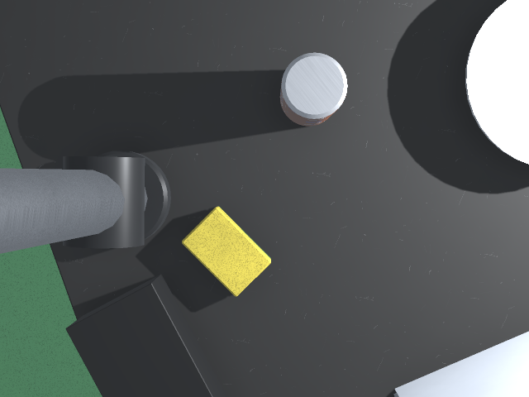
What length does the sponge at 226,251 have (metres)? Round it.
0.09 m

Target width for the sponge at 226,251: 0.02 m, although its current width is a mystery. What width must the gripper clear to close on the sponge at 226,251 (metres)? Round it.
0.06 m

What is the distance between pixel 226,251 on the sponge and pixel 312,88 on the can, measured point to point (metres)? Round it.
0.22 m

